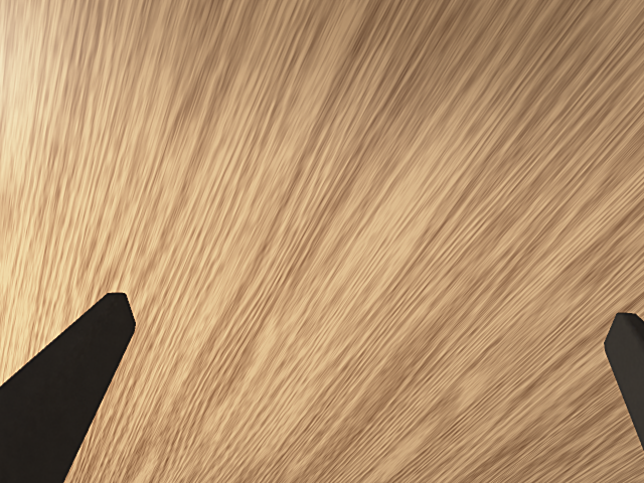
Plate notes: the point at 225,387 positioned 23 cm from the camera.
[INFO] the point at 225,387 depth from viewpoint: 23 cm.
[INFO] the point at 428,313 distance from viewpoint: 19 cm.
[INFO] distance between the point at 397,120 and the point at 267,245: 6 cm.
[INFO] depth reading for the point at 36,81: 15 cm.
